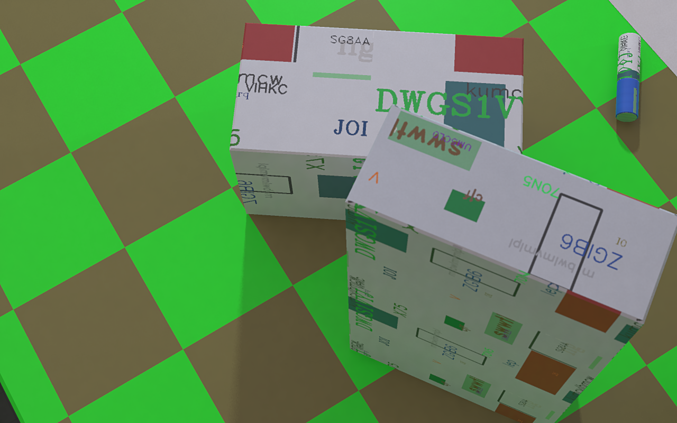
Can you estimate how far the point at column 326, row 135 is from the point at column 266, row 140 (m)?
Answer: 0.024 m
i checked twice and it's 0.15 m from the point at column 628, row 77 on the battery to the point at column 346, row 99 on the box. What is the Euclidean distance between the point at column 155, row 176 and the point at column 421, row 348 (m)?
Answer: 0.159 m
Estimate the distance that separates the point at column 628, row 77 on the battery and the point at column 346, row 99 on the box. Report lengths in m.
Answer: 0.15 m
